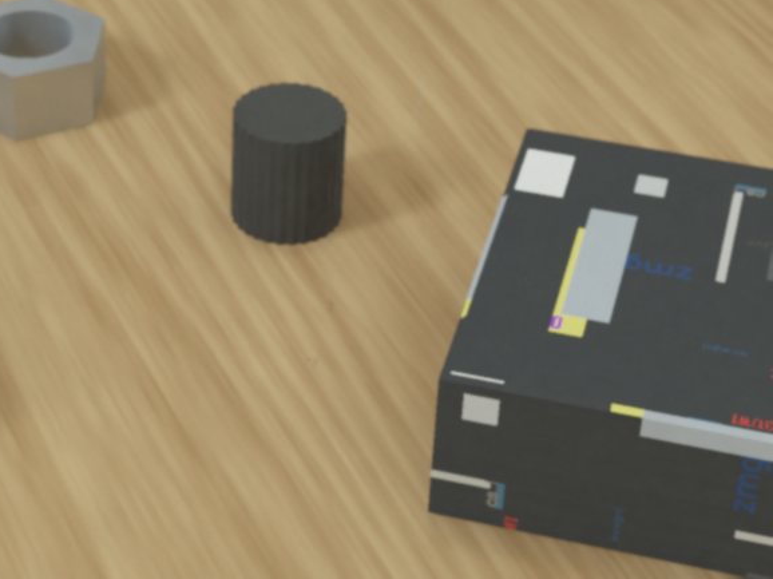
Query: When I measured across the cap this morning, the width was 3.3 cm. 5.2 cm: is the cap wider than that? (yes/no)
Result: No
